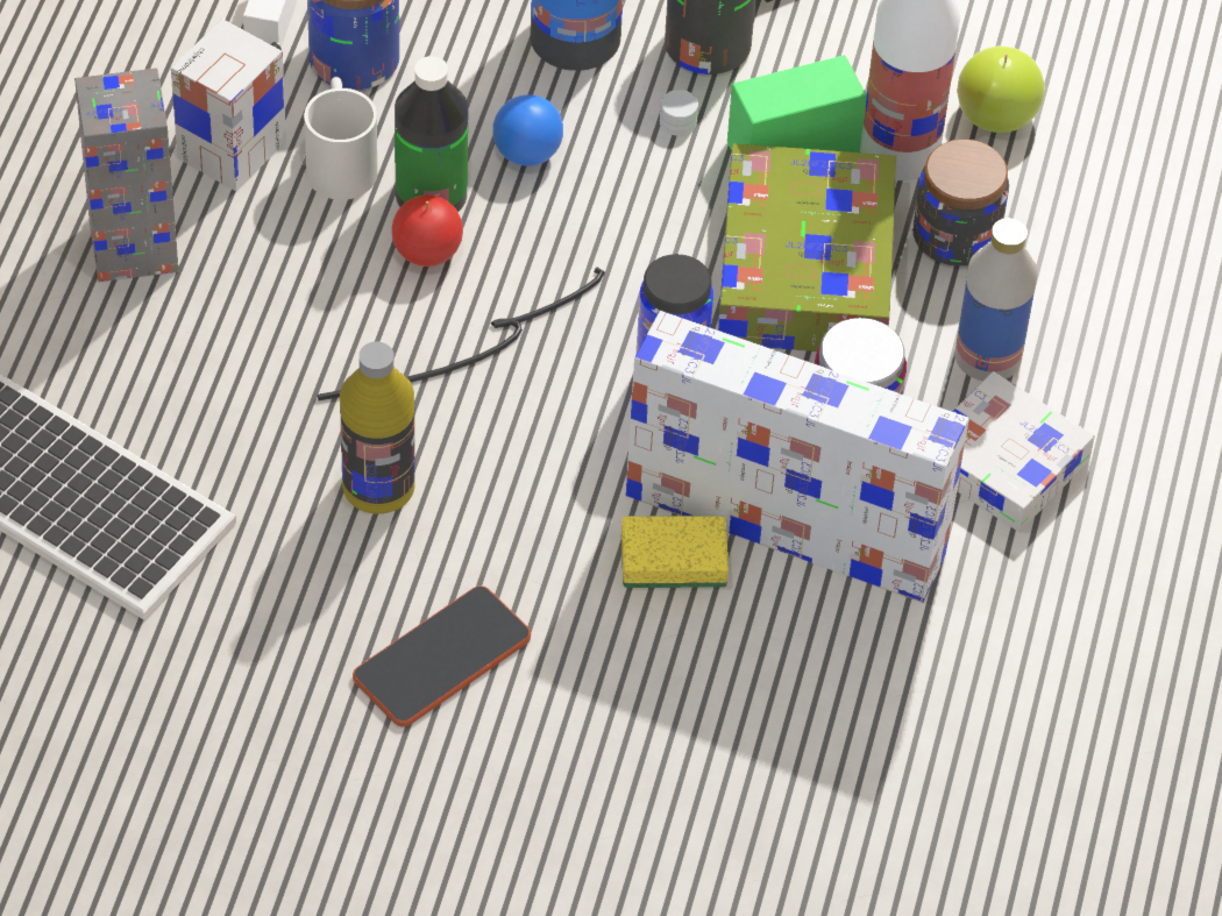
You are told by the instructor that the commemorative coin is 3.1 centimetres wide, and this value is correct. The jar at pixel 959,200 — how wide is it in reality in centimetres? about 8 centimetres
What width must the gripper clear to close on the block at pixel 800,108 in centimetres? about 7 centimetres
